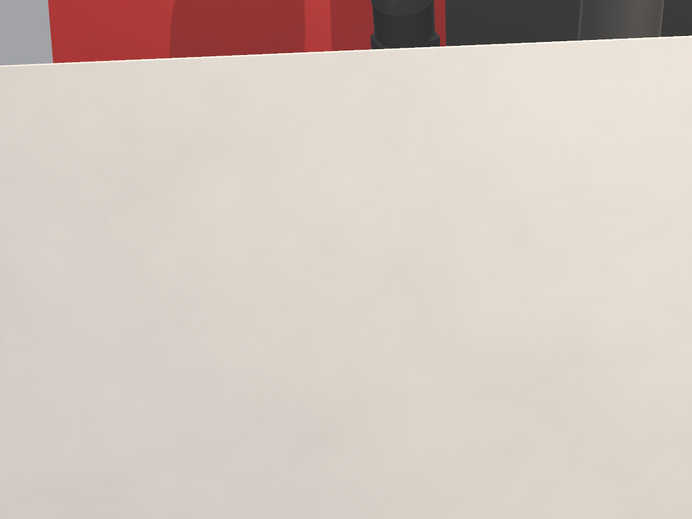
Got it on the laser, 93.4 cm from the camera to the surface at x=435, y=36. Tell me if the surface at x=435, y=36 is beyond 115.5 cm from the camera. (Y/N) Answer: N
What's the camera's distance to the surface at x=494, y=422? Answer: 42.2 cm.
